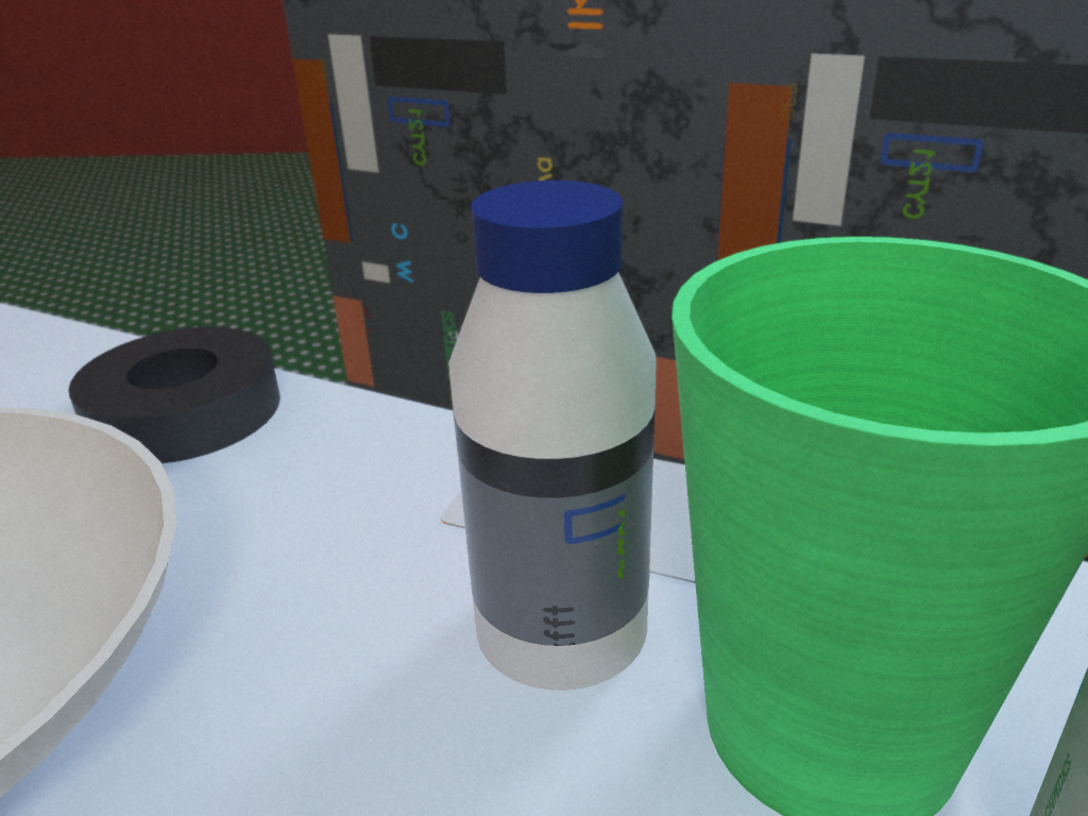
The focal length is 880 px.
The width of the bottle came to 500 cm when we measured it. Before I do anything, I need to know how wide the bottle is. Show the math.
500 cm can't be right, so I'll go by the picture.
Distance ~ 19.1 cm
Edge pixels: (456, 435), (653, 435)
Size in the image = 653 - 456 = 197 px
Actual size = distance * size in the image / focal length = 19.1 * 197 / 880 = 4.3 cm
